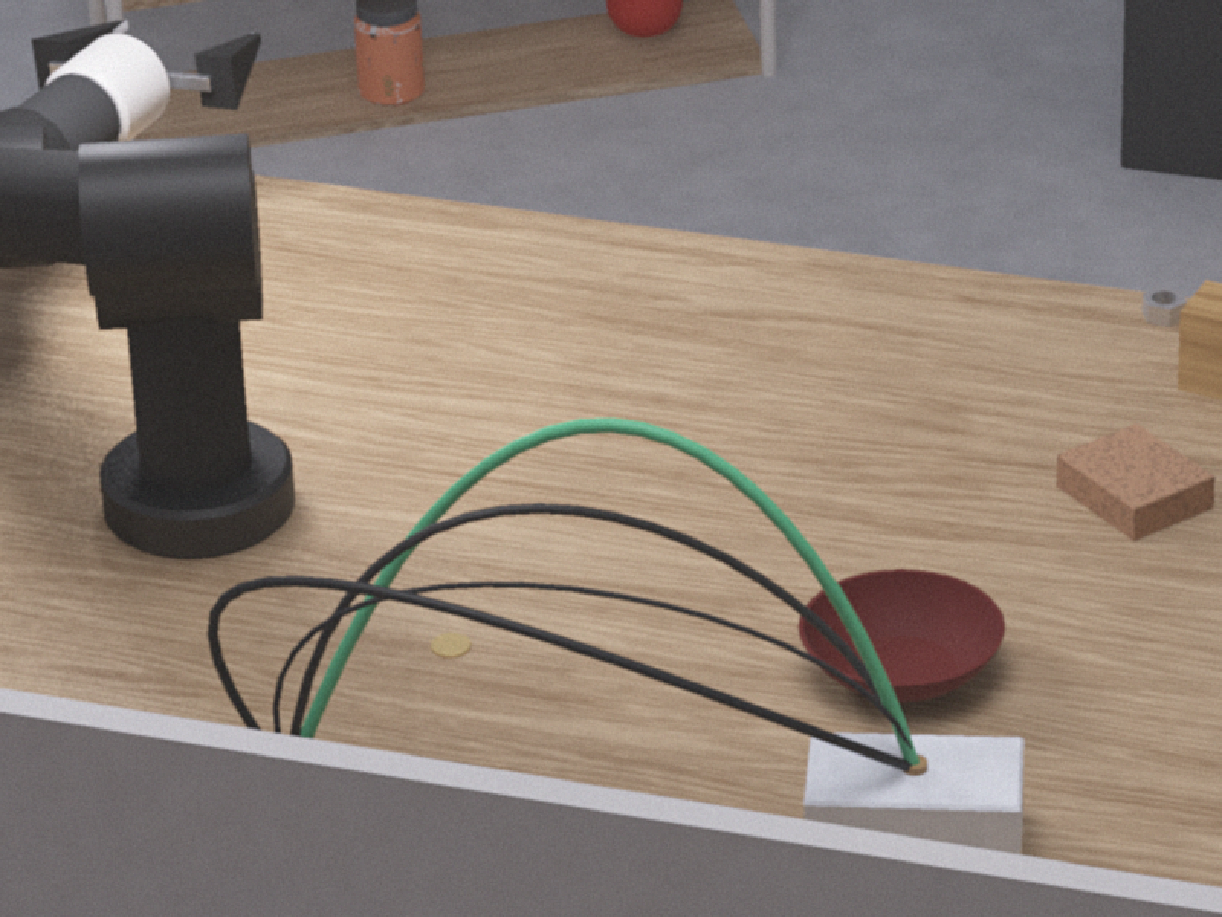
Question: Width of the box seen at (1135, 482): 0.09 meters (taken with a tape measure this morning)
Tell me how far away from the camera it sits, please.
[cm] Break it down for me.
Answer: Actual size ~ 9.0 cm (as stated)
Opposite edges: (1081, 445), (1187, 518)
Apparent size = sqrt((1187 - 1081)**2 + (518 - 445)**2) = 129 px
Focal length ~ 5140 px
Distance = focal length * actual size / apparent size = 5140 * 9.0 / 129 = 358.6 cm
